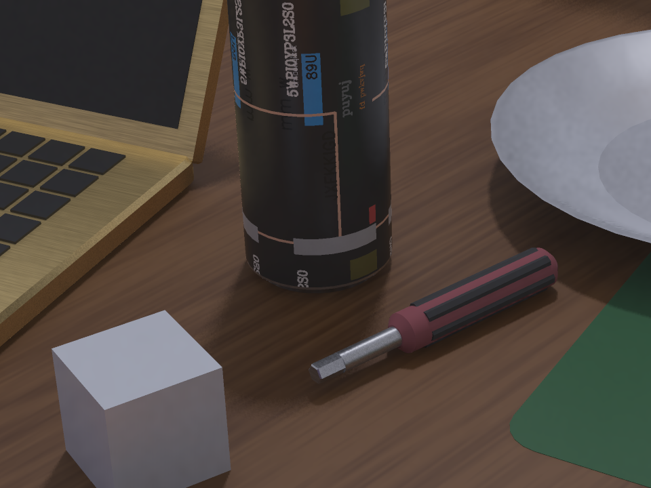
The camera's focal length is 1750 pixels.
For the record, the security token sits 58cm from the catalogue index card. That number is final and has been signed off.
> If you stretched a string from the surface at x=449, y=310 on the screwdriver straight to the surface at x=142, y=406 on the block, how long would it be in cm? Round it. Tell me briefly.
Around 12cm, point to point.
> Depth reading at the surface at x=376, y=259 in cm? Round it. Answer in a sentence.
It's 62cm away.
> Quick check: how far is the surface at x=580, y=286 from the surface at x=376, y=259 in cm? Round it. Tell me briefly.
Just about 7cm.
